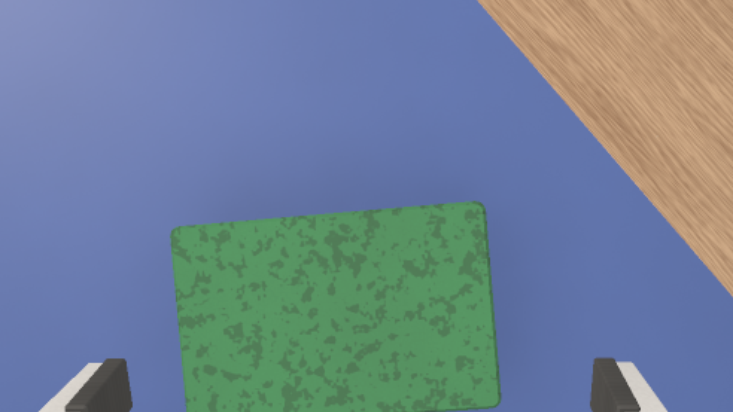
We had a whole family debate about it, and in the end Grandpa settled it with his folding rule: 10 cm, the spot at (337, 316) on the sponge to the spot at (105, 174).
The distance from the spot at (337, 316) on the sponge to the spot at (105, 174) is 10 cm.
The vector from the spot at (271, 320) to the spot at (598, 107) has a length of 71 cm.
